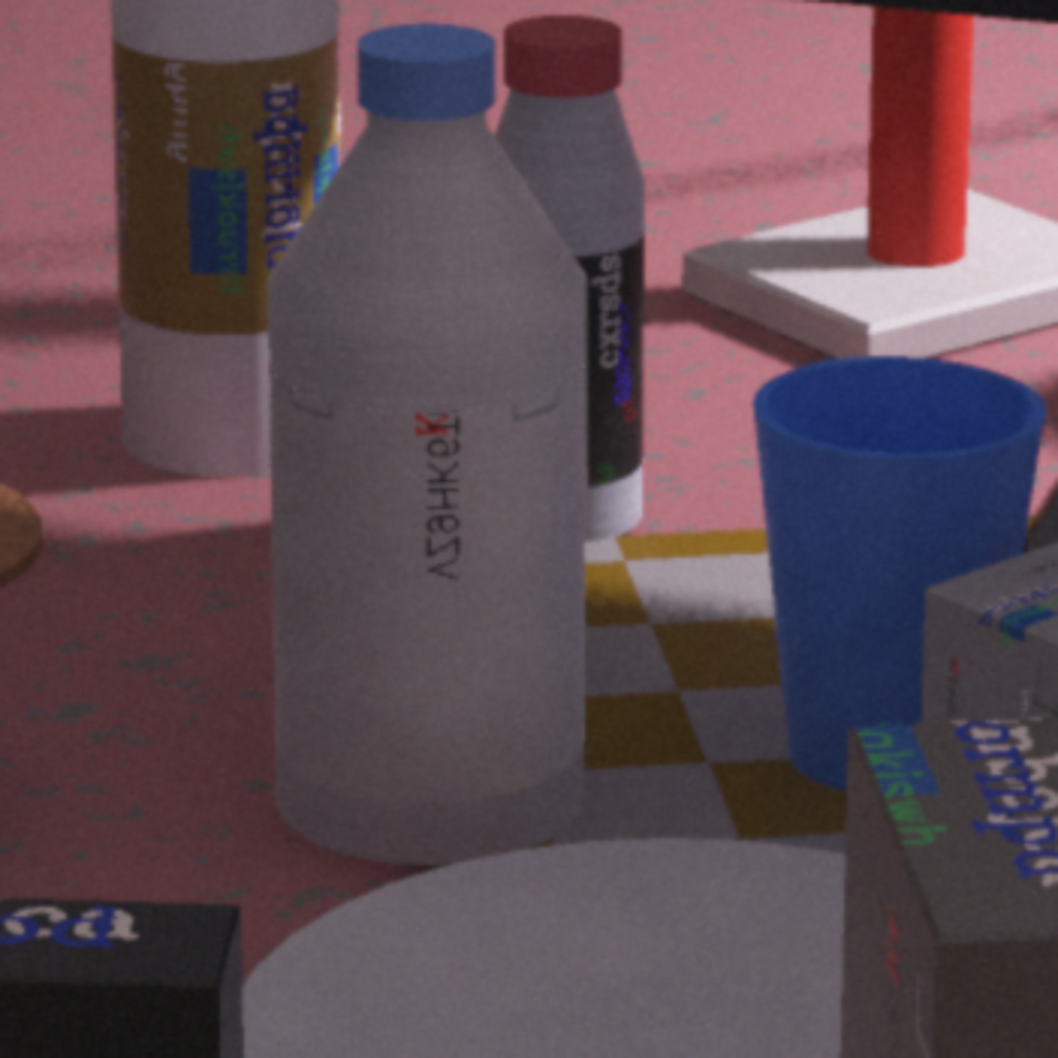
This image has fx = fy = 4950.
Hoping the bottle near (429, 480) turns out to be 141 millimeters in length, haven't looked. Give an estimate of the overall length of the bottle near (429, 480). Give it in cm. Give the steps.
Depth ~ 107.6 cm
Edge pixels: (428, 25), (428, 863)
Size in the image = 863 - 25 = 838 px
Real size = depth * size in the image / focal length = 107.6 * 838 / 4950 = 18.2 cm
